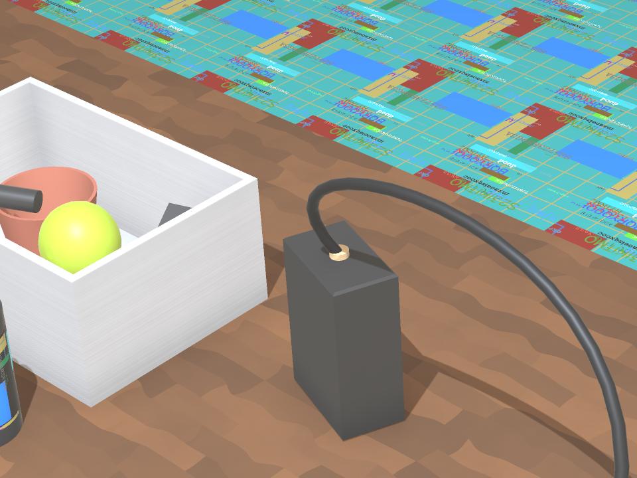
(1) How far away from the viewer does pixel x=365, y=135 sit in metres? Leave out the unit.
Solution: 3.2
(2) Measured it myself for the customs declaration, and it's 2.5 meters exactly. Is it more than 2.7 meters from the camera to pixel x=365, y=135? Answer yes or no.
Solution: No
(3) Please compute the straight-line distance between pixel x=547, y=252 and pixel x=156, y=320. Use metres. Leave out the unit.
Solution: 0.3
